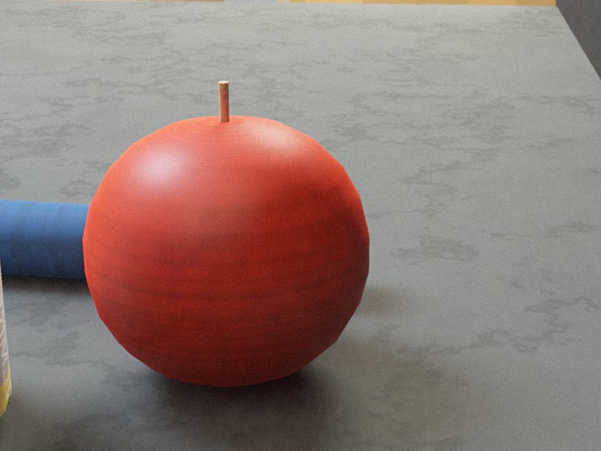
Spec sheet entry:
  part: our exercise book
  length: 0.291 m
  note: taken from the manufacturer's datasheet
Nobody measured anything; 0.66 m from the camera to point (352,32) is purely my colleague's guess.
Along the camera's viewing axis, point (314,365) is 0.318 m out.
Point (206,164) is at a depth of 0.275 m.
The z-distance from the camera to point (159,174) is 0.277 m.
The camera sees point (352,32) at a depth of 0.885 m.
